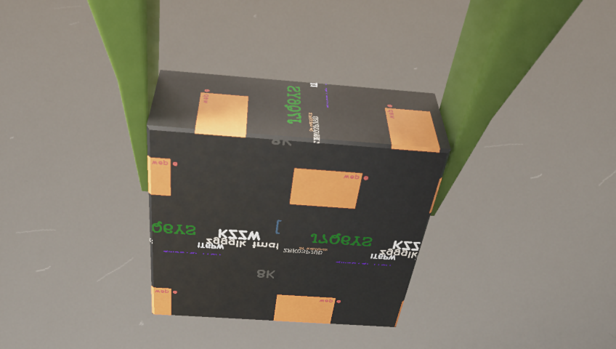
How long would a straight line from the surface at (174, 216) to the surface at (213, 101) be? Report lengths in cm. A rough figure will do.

3 cm

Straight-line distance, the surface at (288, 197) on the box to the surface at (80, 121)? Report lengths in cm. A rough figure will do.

49 cm

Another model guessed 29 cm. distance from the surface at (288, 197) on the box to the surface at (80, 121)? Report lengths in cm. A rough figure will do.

49 cm

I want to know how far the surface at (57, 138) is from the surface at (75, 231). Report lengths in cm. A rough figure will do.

13 cm

